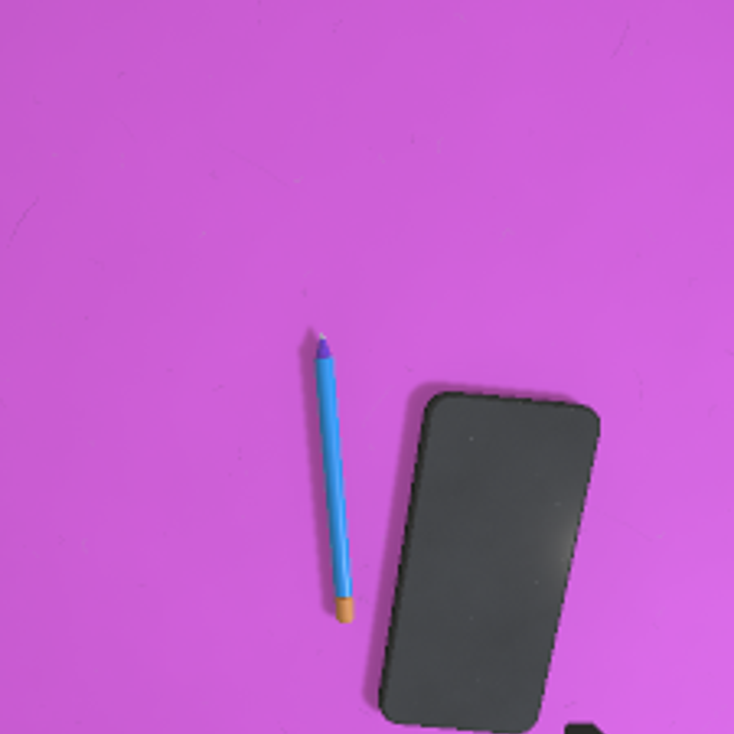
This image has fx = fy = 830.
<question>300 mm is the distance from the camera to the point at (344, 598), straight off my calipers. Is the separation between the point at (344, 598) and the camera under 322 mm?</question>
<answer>Yes</answer>
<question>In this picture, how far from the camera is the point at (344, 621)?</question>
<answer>300 mm</answer>
